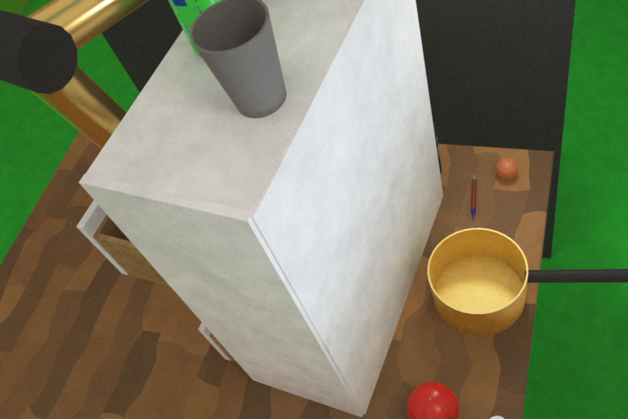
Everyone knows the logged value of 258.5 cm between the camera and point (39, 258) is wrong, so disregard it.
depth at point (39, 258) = 153.3 cm
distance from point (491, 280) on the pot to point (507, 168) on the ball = 23.8 cm
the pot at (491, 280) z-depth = 122.9 cm
